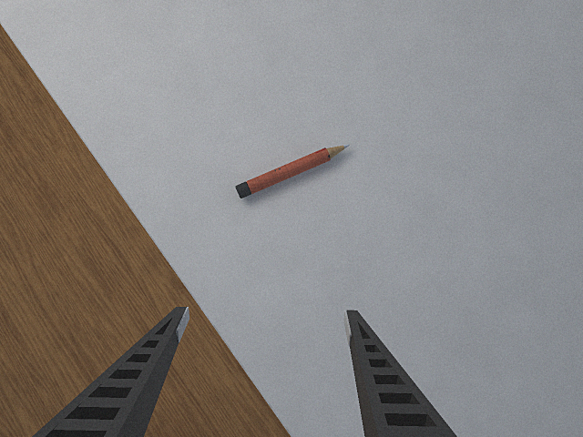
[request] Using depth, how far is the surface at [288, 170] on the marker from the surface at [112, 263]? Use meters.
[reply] 0.937 m
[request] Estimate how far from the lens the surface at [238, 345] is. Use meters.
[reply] 0.357 m
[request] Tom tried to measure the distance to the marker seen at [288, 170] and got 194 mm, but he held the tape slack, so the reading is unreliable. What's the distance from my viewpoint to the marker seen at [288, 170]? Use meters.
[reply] 0.386 m
